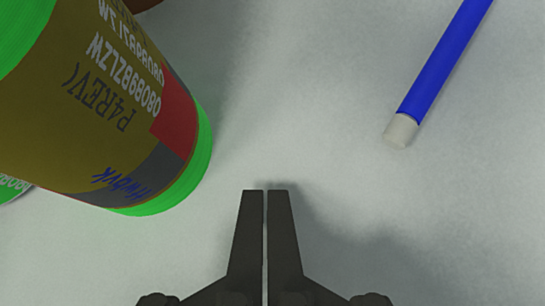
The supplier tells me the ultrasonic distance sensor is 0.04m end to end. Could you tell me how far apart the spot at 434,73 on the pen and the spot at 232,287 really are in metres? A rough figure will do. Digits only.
0.08
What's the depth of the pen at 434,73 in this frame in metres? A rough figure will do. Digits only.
0.13
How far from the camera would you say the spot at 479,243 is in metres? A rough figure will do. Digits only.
0.13
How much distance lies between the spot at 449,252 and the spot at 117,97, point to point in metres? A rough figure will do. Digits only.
0.09
